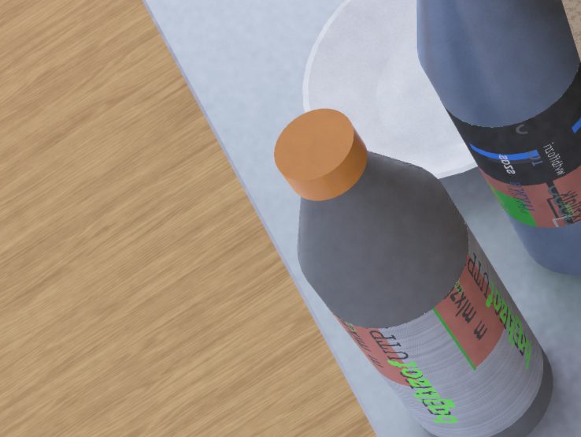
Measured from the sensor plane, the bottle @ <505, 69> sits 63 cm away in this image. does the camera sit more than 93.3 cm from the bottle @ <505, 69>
nope
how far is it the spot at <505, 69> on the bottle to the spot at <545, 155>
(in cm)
5.4 cm
